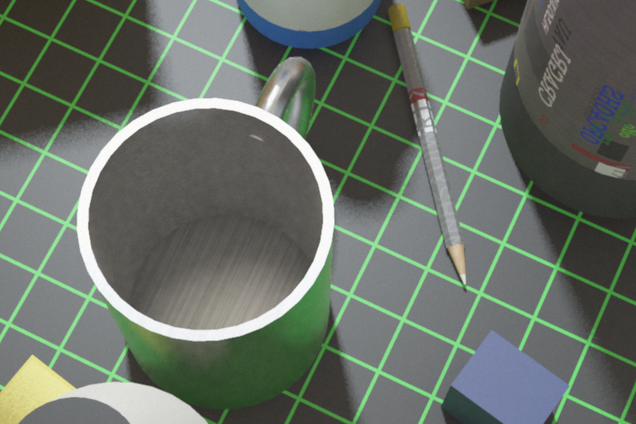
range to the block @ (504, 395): 45 centimetres
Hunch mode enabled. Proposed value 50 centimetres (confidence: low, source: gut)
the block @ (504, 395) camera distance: 45 centimetres
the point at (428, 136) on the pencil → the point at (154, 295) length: 12 centimetres
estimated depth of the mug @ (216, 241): 50 centimetres
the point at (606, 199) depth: 49 centimetres
